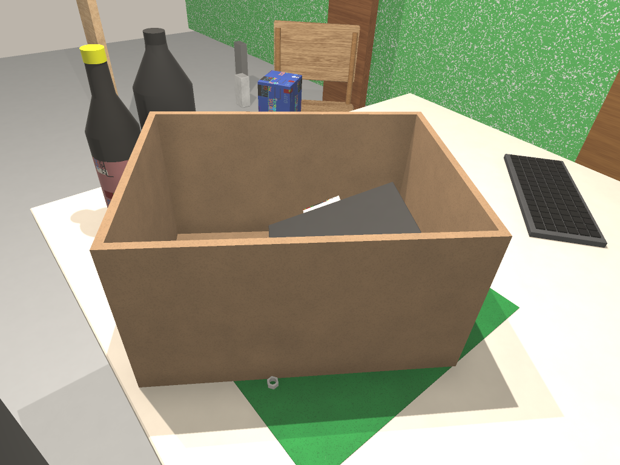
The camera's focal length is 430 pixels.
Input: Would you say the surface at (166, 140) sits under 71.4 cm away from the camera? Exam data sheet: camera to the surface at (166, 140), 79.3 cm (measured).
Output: no
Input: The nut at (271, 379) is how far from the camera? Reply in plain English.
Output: The nut at (271, 379) is at a depth of 66.8 cm.
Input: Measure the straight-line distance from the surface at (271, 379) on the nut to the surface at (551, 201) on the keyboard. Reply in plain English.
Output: The Euclidean distance from the surface at (271, 379) on the nut to the surface at (551, 201) on the keyboard measures 82.2 cm.
